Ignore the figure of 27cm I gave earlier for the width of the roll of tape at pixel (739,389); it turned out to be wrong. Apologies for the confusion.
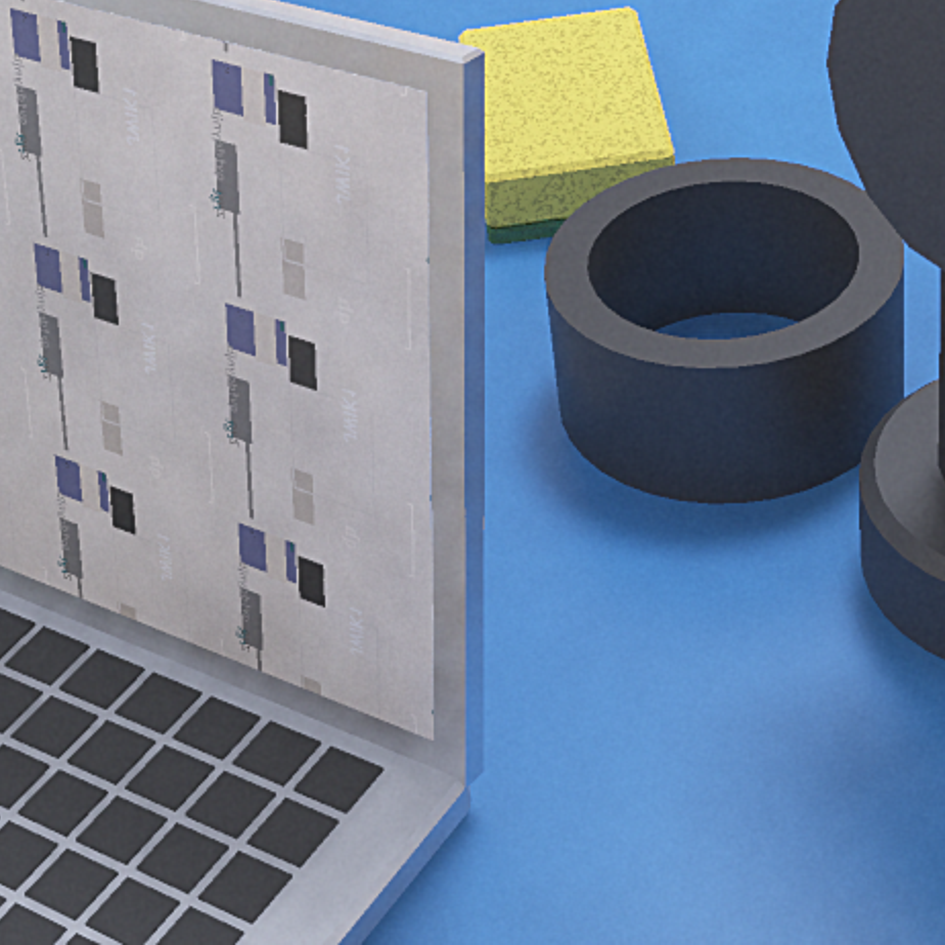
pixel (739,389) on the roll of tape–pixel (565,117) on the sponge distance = 17cm
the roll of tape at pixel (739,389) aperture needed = 10cm
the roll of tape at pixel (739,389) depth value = 65cm
